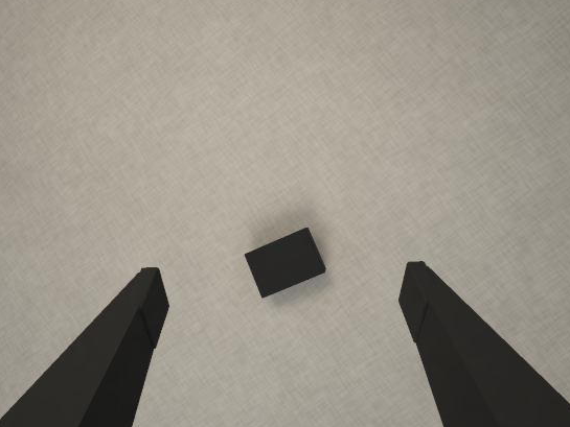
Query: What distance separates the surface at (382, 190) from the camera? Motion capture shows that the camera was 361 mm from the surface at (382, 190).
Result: The camera is 361 mm from the surface at (382, 190).
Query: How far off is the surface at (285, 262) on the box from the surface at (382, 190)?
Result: It comes to 124 mm.
